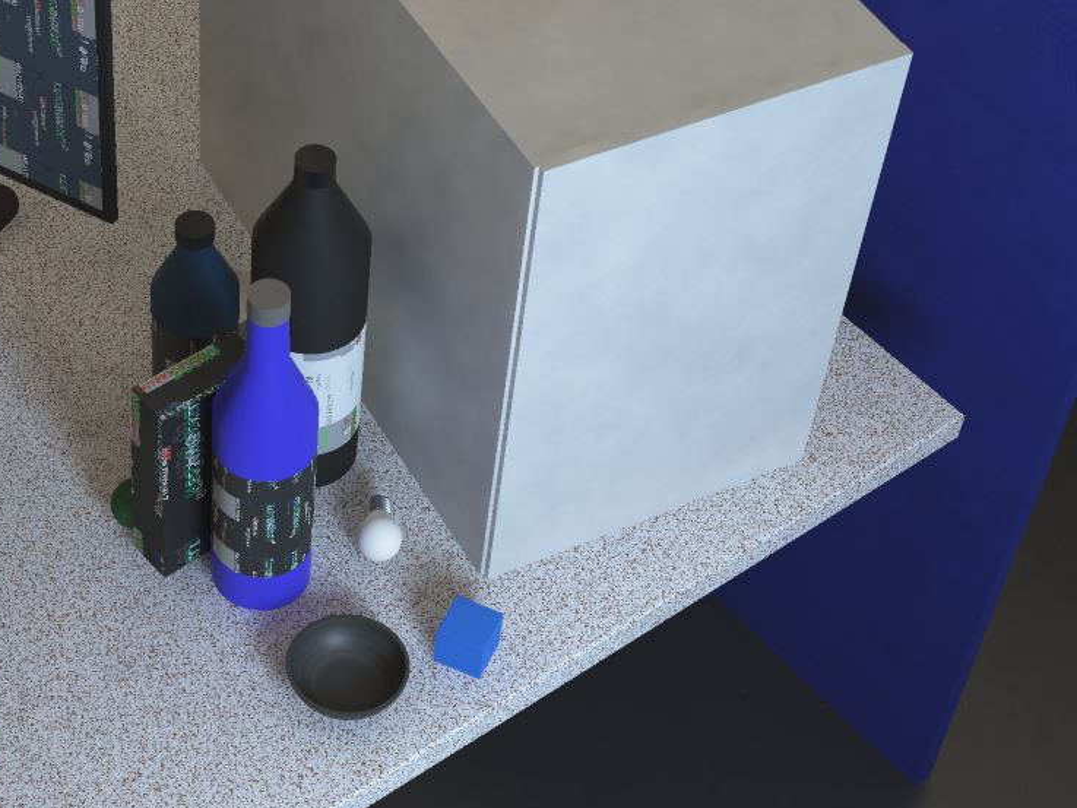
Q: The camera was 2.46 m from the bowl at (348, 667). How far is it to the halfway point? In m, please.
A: 1.23 m
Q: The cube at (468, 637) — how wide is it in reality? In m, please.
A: roughly 0.06 m
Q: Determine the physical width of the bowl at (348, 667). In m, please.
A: roughly 0.12 m
